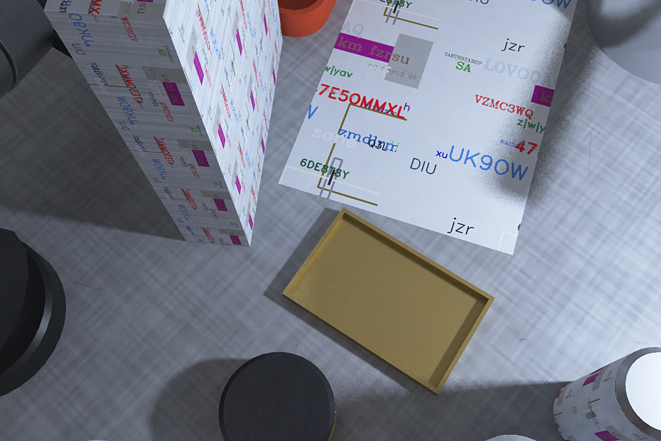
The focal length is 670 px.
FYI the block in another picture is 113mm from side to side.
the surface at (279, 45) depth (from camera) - 627mm.
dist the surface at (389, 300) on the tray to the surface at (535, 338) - 119mm.
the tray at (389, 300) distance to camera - 541mm.
